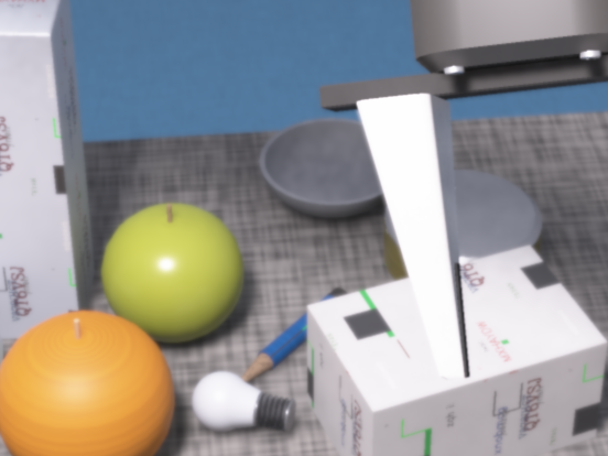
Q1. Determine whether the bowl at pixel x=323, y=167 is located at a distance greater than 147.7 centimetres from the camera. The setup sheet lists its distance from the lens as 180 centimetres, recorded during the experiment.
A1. yes

